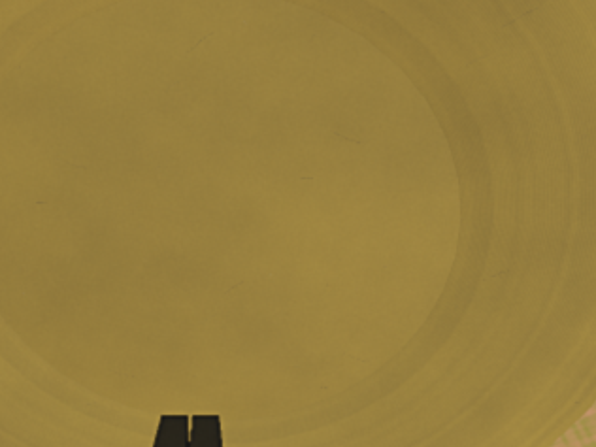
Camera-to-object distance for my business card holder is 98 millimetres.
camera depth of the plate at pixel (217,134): 196 millimetres
